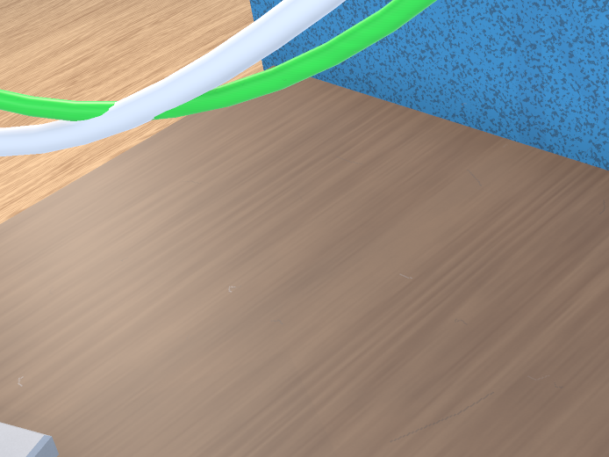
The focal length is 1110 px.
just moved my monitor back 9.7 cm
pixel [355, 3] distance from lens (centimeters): 68
